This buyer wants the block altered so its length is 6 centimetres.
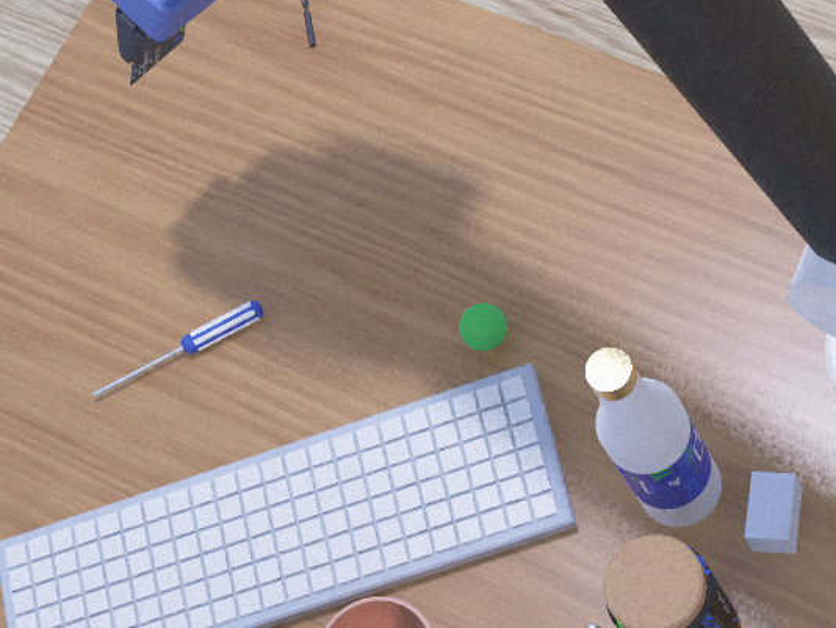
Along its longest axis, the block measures 5 centimetres.
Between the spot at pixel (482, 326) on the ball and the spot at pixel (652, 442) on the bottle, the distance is 24 centimetres.
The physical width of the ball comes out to 3 centimetres.
